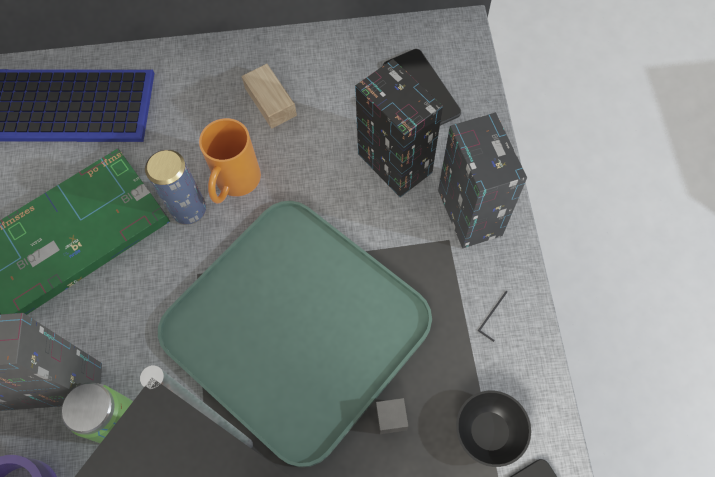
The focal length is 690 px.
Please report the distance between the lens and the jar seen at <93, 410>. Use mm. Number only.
818
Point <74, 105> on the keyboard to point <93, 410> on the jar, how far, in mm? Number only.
515
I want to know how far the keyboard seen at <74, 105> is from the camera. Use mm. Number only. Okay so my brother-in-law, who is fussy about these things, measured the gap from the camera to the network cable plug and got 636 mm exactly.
1094
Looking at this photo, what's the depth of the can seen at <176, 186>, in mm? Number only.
919
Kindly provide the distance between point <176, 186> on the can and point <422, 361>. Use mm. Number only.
404
